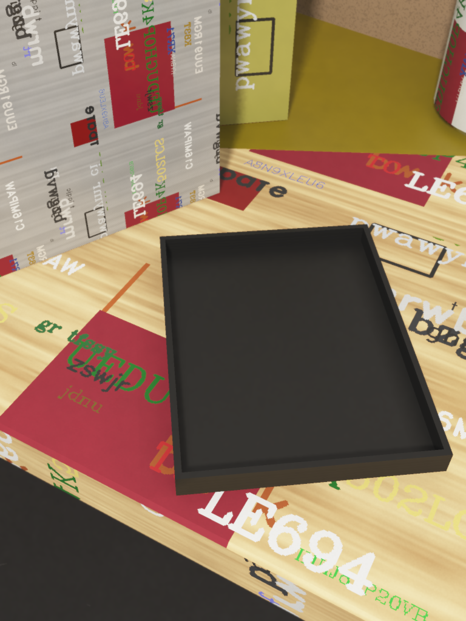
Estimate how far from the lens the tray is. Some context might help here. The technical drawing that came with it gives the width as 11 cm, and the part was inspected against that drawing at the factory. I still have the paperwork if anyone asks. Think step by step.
Real size = 11.0 cm (your figure)
Edge pixels: (167, 366), (414, 350)
Apparent size = √((414 − 167)² + (366 − 350)²) = 248 px
Focal length ≈ 730 px
Depth = focal length × real size ÷ apparent size = 730 × 11.0 ÷ 248 = 32.4 cm
